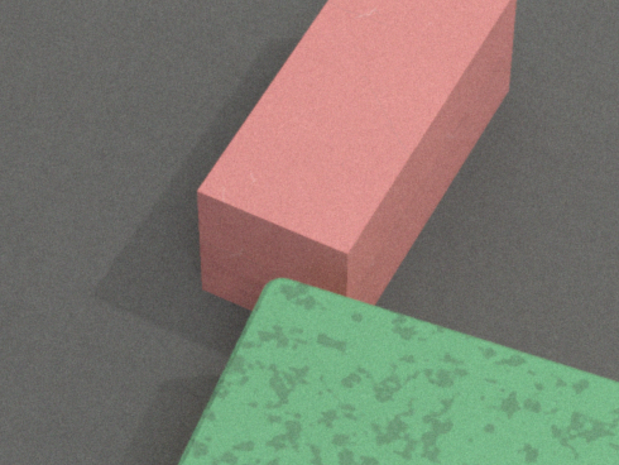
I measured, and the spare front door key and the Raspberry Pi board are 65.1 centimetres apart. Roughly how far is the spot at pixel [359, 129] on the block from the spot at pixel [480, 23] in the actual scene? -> Roughly 3.2 centimetres
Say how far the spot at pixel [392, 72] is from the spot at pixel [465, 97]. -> Roughly 1.6 centimetres
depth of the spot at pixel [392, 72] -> Roughly 51.2 centimetres
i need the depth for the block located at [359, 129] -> Roughly 50.4 centimetres
